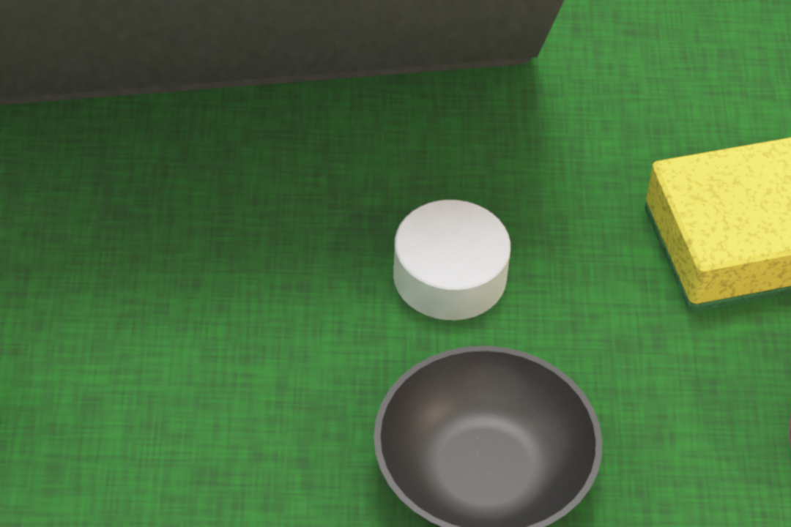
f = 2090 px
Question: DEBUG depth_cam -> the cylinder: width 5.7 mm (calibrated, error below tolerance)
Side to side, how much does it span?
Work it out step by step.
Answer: 5.7 mm can't be right, so I'll go by the picture.
Distance ≈ 103.4 cm
Opposite edges: (394, 256), (508, 262)
Size in pixels = √((508 − 394)² + (262 − 256)²) = 114 px
Actual size = distance × size in pixels ÷ focal length = 103.4 × 114 ÷ 2090 = 5.6 cm
